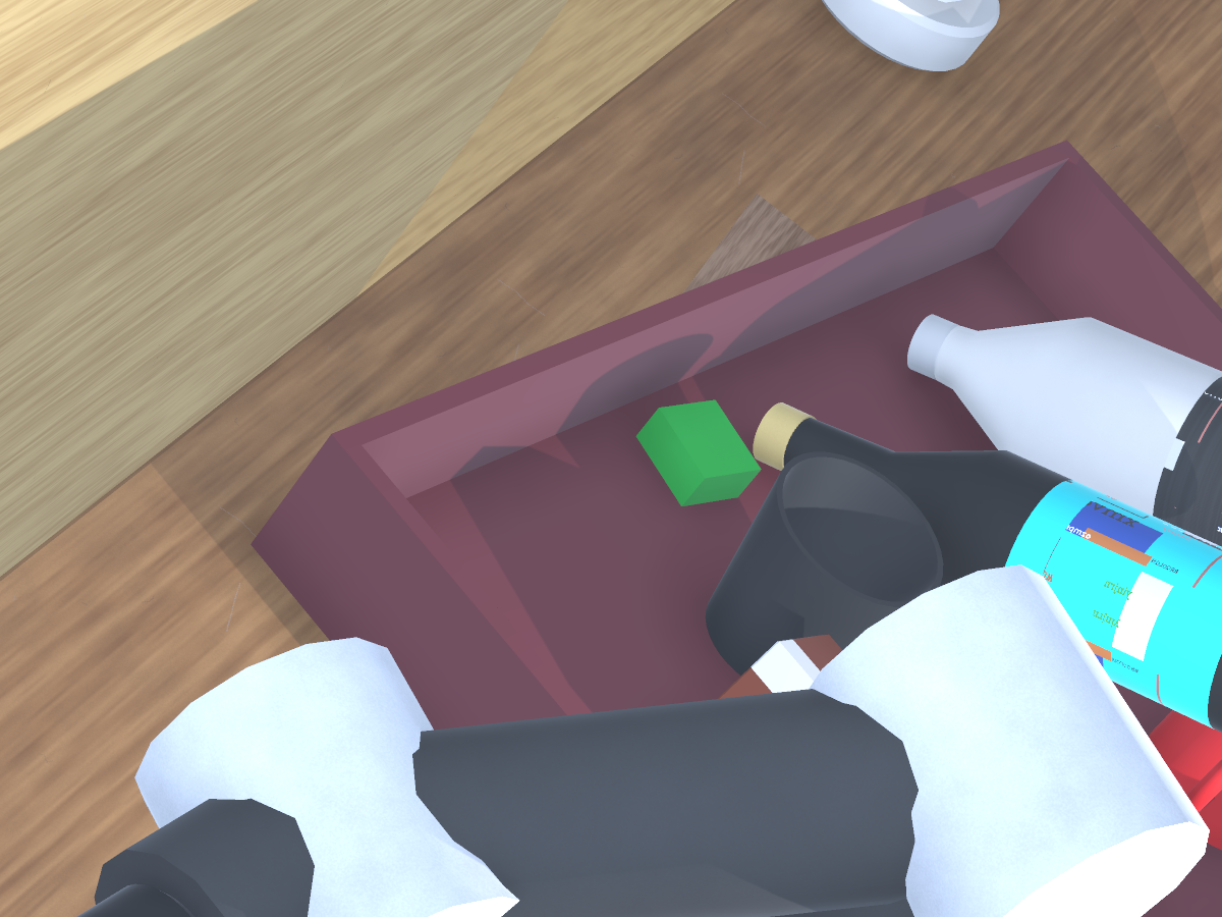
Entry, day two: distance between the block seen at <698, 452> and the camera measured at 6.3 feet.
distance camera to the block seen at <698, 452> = 6.3 feet
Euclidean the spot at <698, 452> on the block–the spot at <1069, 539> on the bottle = 0.6 feet
